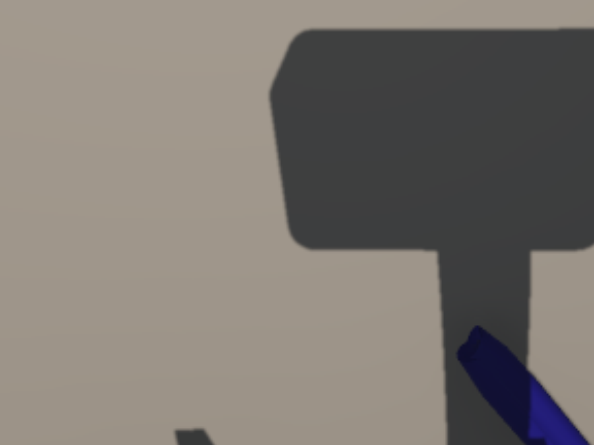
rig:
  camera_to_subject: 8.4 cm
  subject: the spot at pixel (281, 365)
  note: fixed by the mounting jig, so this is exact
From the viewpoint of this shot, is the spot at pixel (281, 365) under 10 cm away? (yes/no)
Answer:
Yes
